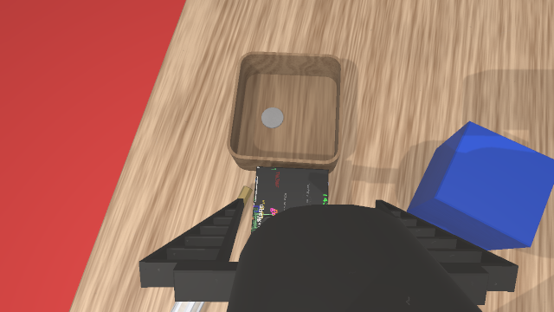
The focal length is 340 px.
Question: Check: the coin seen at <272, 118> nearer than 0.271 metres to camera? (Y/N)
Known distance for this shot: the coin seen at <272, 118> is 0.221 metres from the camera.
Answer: Y.

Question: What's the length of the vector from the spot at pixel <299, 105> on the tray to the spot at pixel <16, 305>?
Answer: Approx. 0.94 metres.

